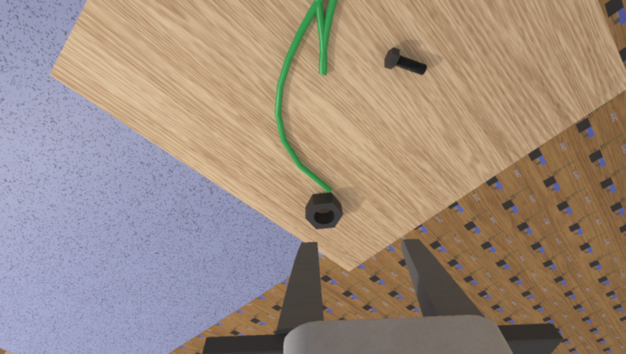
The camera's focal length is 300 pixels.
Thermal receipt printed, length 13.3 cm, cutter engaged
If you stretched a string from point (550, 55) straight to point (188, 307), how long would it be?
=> ~56.1 cm
